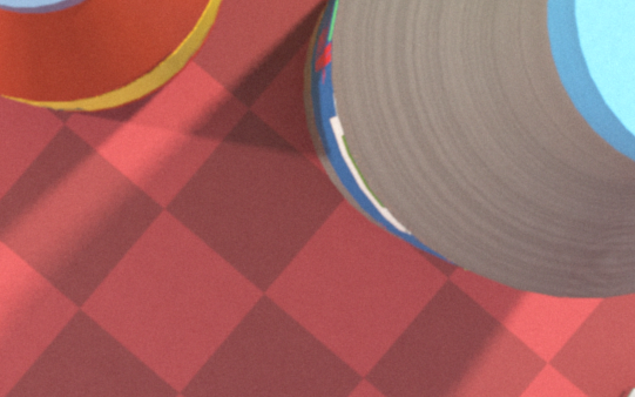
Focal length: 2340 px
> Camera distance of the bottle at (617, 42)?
~193 millimeters
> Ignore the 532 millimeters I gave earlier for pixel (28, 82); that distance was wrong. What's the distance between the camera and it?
~336 millimeters
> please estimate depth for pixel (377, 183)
~285 millimeters
